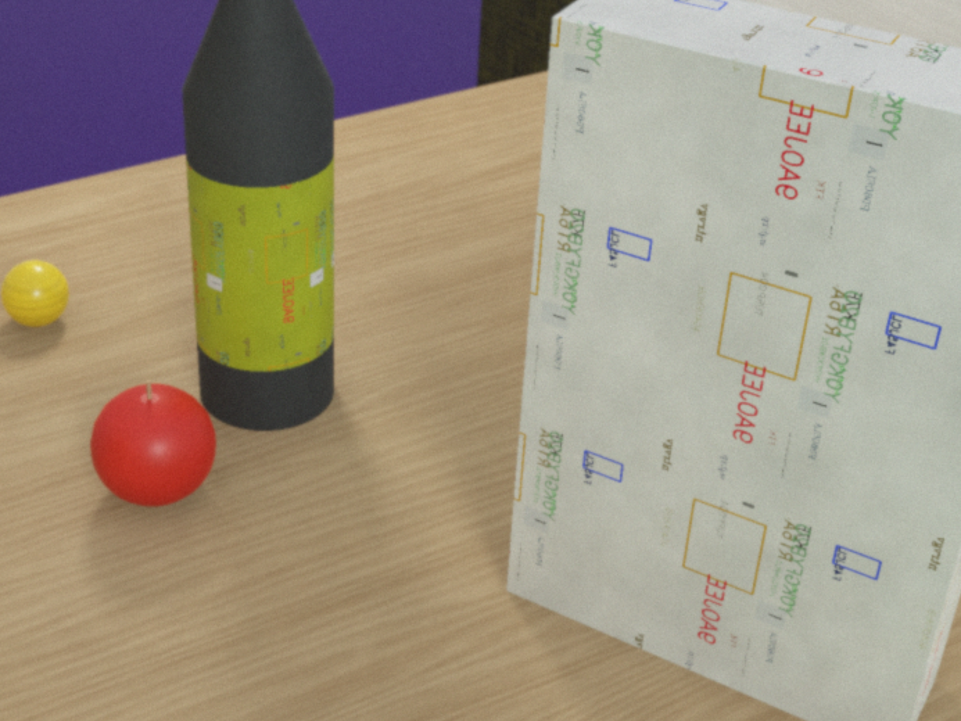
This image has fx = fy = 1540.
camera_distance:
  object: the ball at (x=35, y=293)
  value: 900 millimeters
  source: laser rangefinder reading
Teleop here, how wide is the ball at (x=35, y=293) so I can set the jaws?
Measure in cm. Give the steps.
Distance ≈ 90.0 cm (your figure)
Endpoints: (2, 293), (68, 293)
Size in the image = 68 − 2 = 66 px
Physical size = distance × size in the image / focal length = 90.0 × 66 / 1540 = 3.9 cm
